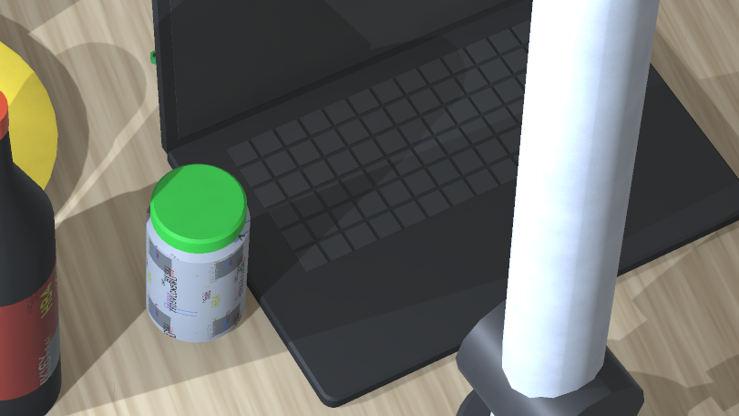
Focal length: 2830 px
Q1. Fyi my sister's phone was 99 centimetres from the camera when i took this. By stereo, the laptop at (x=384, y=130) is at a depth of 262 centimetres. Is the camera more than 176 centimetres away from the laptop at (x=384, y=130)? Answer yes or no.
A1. yes

